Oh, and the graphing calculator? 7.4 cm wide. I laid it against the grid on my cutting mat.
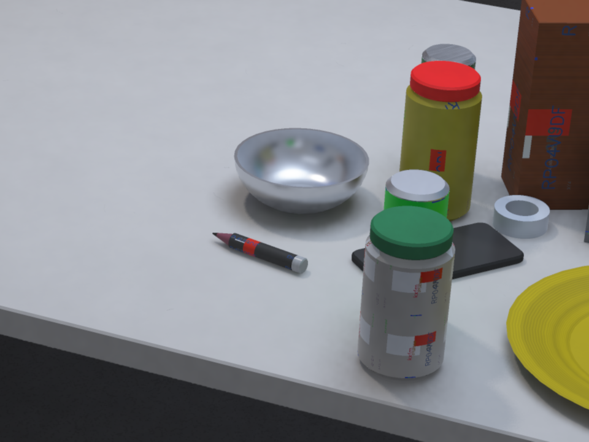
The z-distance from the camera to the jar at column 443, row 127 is 154 cm.
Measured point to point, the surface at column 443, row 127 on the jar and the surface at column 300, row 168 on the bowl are 18 cm apart.
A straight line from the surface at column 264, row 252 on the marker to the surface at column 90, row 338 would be 19 cm long.
